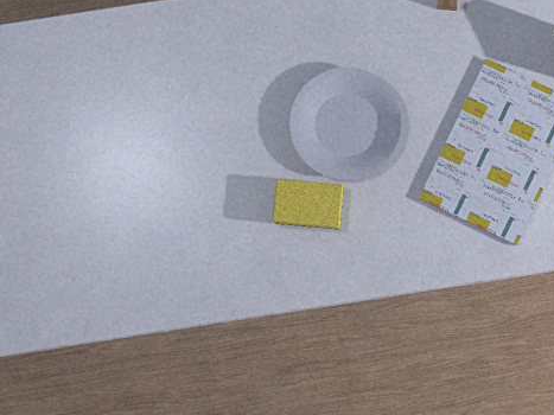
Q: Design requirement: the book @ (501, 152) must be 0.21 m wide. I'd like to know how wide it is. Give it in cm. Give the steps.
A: Distance from the camera ~ 250.8 cm
Endpoints: (452, 128), (549, 174)
Apparent size = sqrt((549 - 452)**2 + (174 - 128)**2) = 107 px
Focal length ~ 1630 px
Actual size = distance from the camera * apparent size / focal length = 250.8 * 107 / 1630 = 16.5 cm
